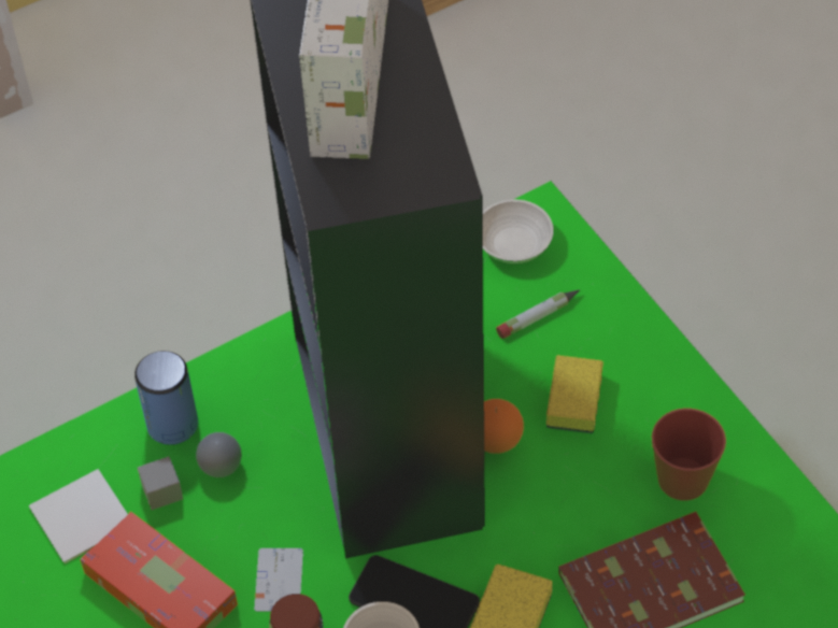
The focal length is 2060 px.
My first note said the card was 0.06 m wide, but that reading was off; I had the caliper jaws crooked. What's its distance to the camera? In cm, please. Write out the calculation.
Physical size ~ 5.2 cm
Edge pixels: (257, 578), (300, 580)
Size in the image = sqrt((300 - 257)**2 + (580 - 578)**2) = 43 px
Distance = focal length * physical size / size in the image = 2060 * 5.2 / 43 = 249.1 cm
